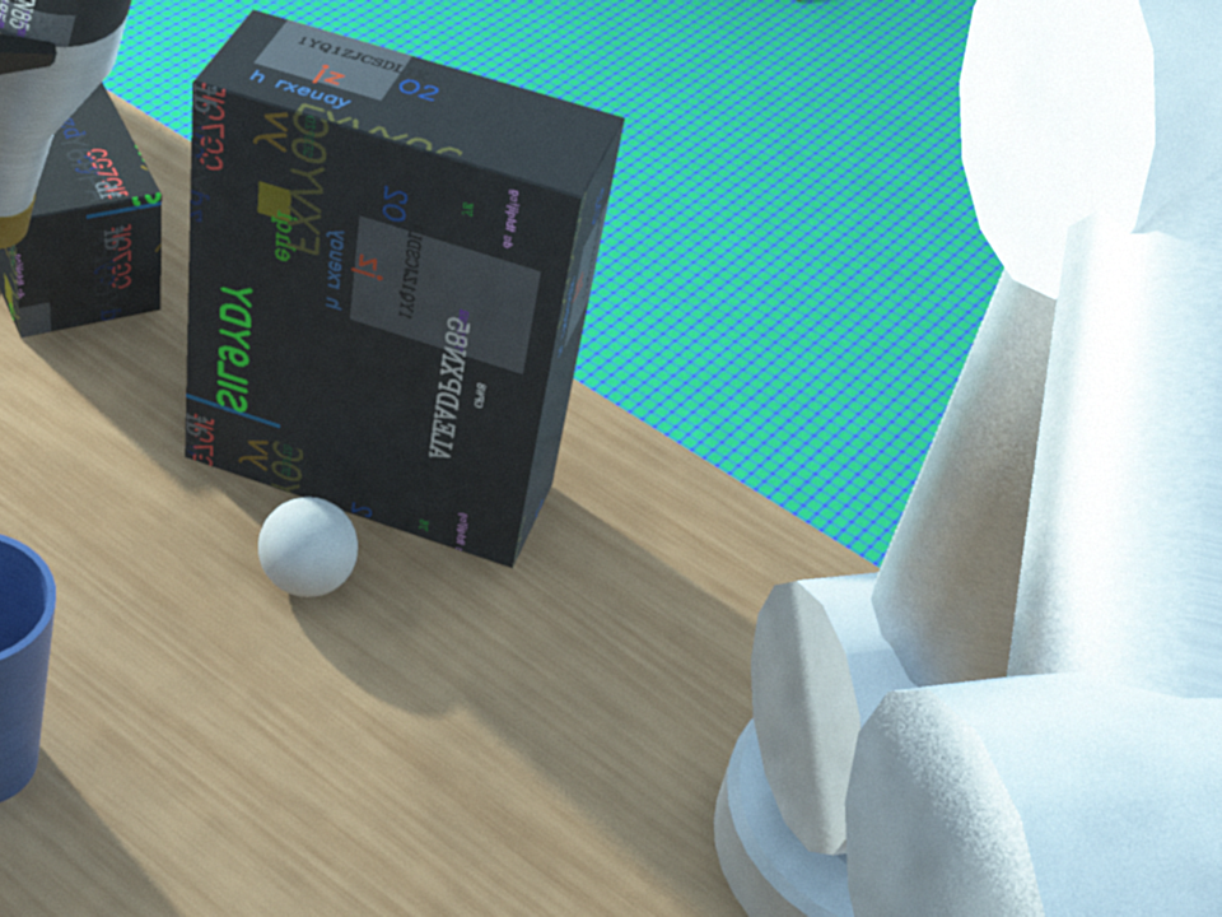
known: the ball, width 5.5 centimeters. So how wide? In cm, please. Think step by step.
Actual size ≈ 5.5 cm (from the question)
Answer: 5.5 cm
